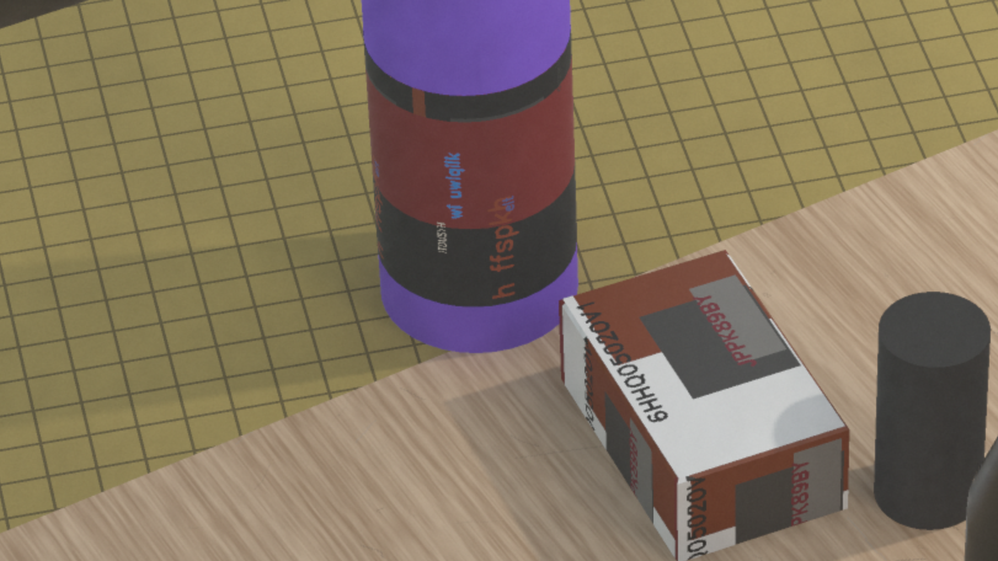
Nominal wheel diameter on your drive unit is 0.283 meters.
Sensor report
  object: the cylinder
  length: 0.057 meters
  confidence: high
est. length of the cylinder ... 0.057 meters
